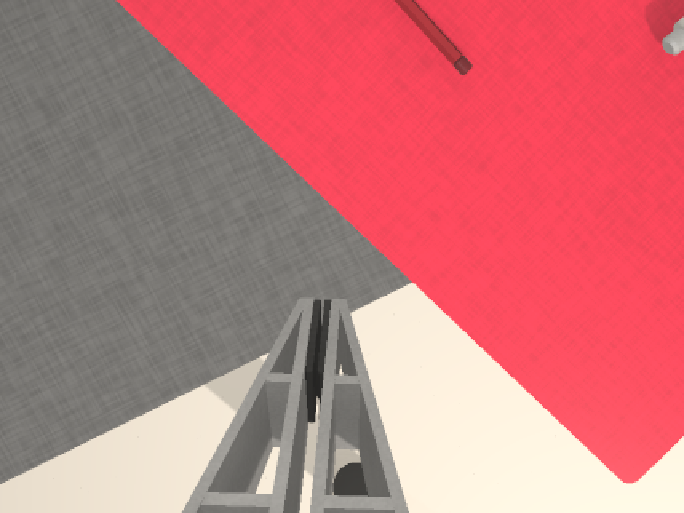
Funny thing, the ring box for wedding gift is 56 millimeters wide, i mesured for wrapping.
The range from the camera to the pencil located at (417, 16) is 394 millimeters.
